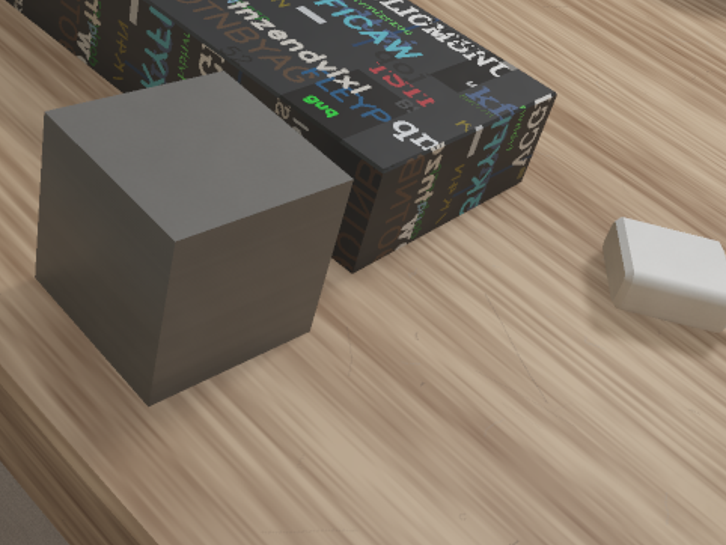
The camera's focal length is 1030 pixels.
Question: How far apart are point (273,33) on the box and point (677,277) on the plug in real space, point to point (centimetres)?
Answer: About 13.8 cm.

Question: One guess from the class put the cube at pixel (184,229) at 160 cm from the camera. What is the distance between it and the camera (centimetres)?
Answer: About 20.6 cm.

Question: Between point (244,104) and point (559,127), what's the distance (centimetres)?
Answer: About 16.6 cm.

